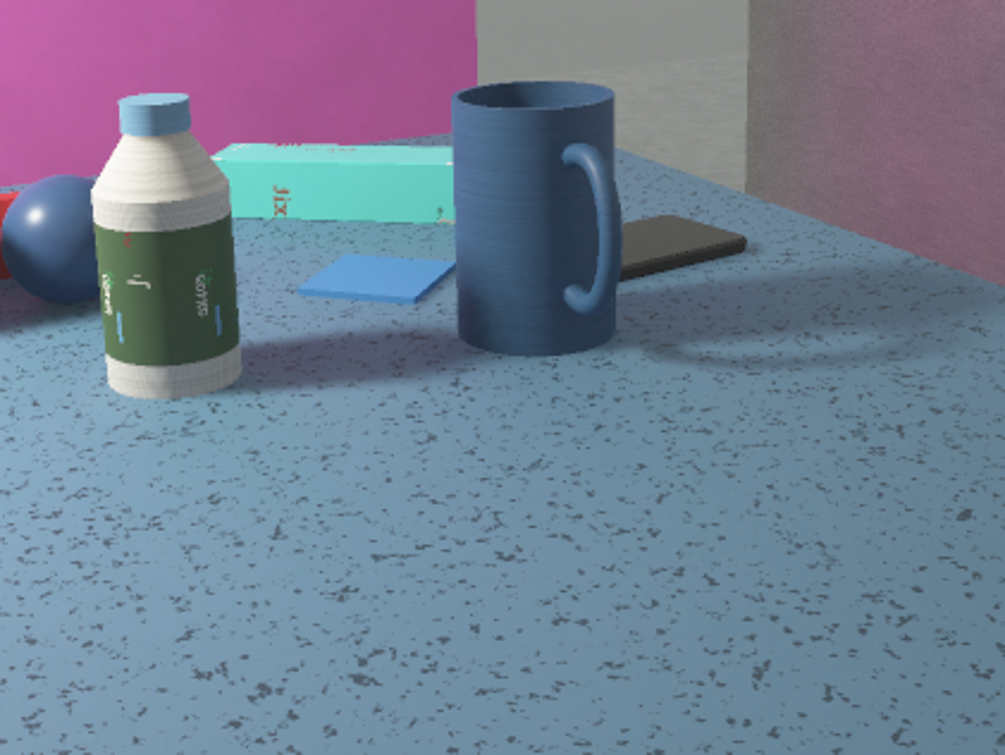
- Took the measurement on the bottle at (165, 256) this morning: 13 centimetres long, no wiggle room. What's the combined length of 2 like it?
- 26 centimetres
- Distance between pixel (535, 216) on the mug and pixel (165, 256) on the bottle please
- Approximately 16.2 centimetres
